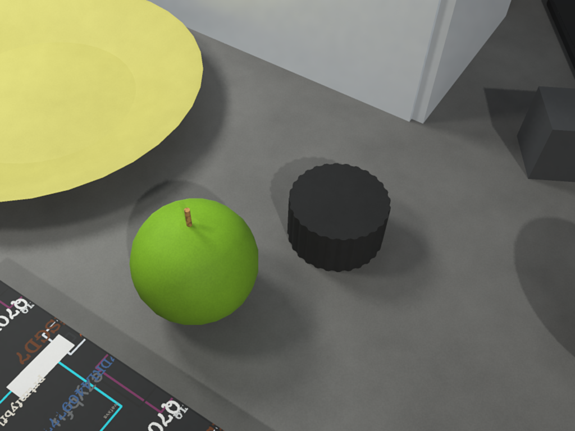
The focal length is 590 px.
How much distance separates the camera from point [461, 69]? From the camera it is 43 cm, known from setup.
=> 43 cm
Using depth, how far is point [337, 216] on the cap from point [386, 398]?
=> 9.3 cm
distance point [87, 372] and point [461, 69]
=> 32.8 cm
